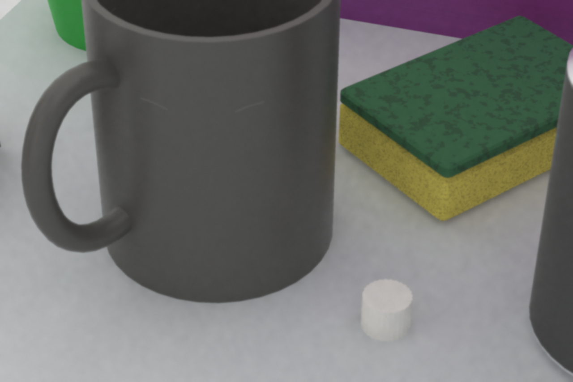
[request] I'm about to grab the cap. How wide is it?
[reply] about 1.7 centimeters
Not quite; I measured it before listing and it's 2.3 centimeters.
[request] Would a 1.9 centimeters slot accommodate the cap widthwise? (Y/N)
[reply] N
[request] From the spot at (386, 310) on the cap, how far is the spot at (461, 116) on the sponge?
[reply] about 14 centimeters
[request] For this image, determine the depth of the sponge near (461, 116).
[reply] about 72.9 centimeters
